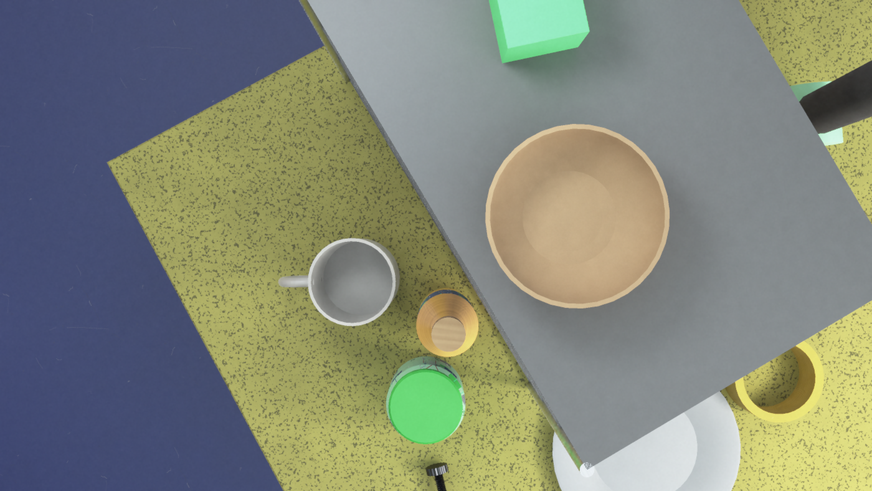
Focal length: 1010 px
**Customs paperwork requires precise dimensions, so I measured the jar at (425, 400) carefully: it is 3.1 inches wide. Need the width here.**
3.1 inches

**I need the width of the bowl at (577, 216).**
4.7 inches

